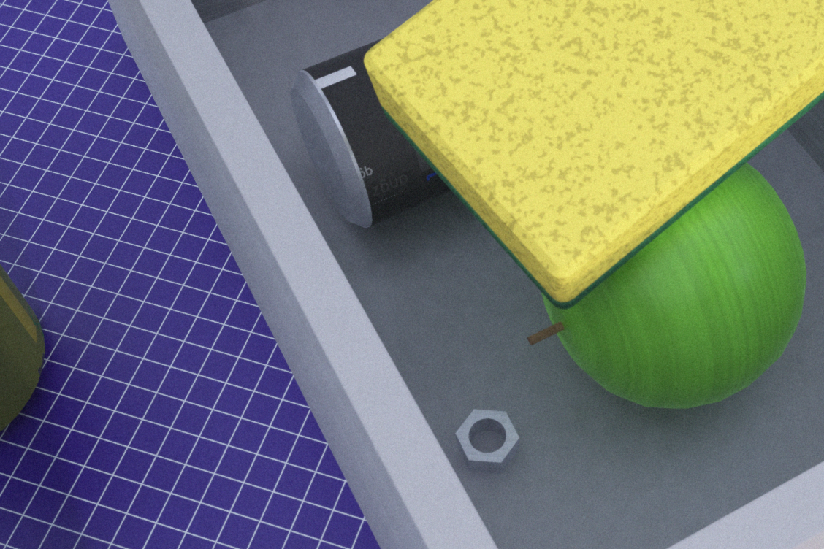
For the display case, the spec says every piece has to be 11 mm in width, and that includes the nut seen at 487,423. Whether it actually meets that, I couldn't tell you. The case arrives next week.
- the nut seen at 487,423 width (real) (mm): 18
